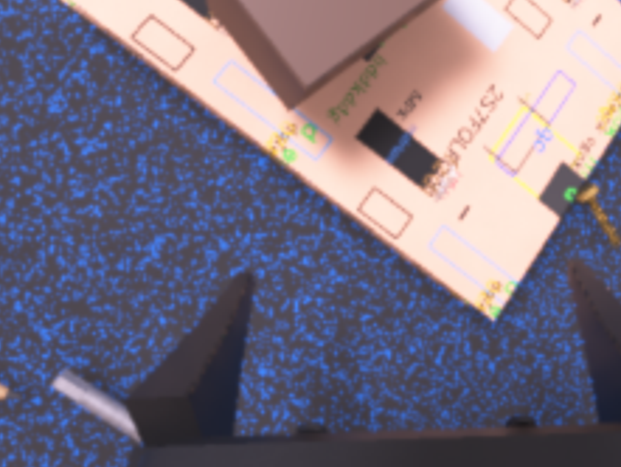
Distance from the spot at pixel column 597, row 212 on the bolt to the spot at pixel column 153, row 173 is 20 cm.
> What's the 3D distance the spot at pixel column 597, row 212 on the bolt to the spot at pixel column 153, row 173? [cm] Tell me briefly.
20 cm
